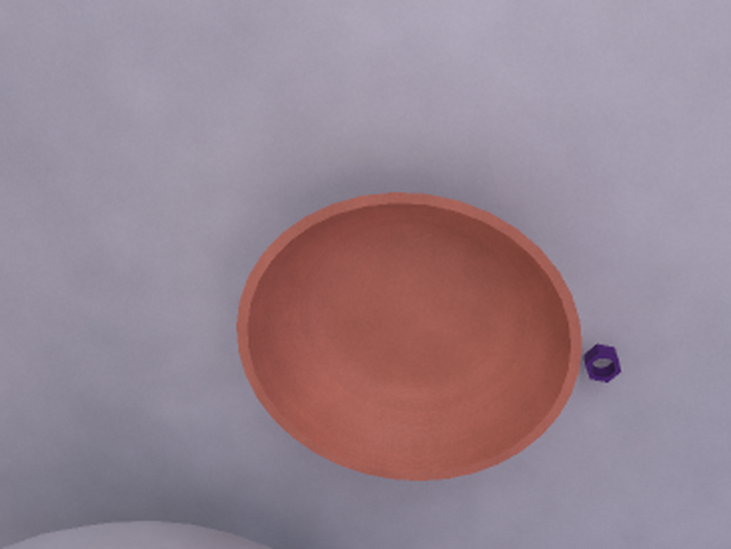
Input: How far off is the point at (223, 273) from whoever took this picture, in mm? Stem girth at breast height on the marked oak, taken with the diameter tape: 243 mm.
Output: around 272 mm
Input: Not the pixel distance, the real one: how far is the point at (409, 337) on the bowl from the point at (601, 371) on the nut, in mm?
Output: around 58 mm
